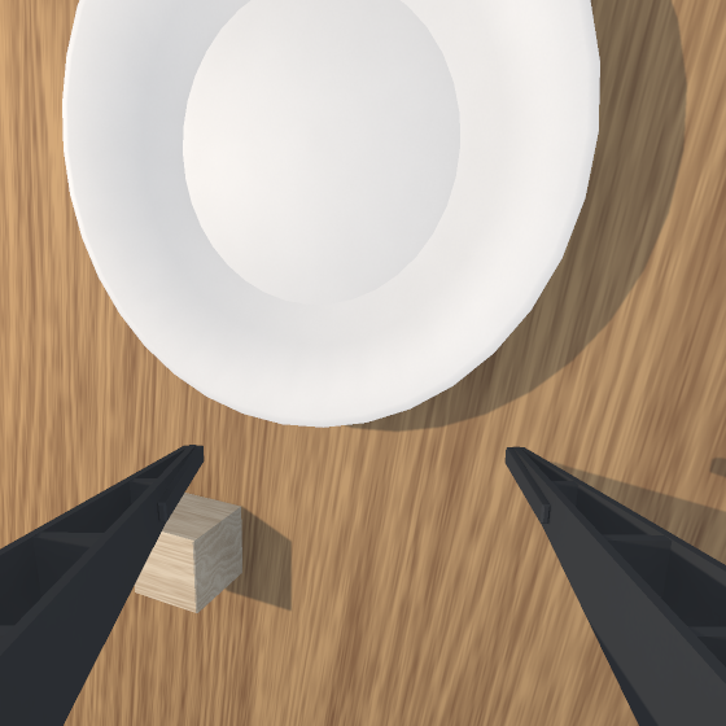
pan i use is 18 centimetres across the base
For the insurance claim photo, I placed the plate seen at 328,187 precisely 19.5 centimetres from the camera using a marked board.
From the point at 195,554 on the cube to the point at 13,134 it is 19.5 centimetres.
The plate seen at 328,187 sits 19.5 centimetres from the camera.
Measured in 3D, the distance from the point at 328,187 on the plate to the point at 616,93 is 9 centimetres.
